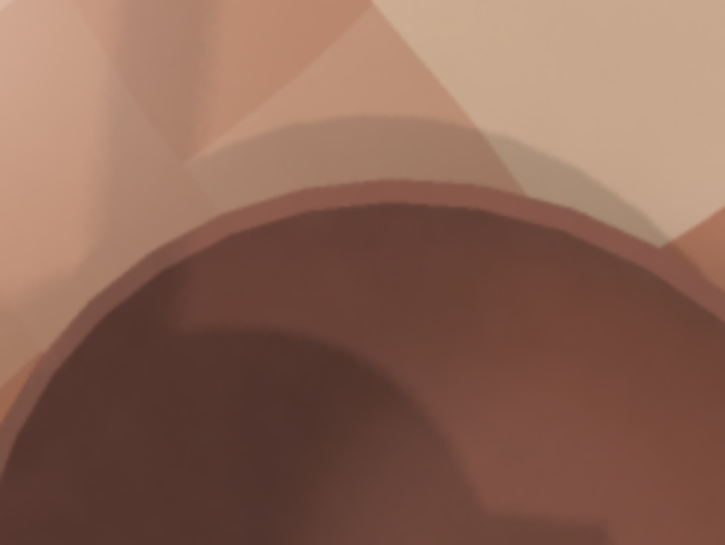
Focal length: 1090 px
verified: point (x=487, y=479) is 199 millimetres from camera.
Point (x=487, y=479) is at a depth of 199 millimetres.
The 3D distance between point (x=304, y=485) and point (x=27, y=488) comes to 50 millimetres.
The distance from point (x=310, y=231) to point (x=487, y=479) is 60 millimetres.
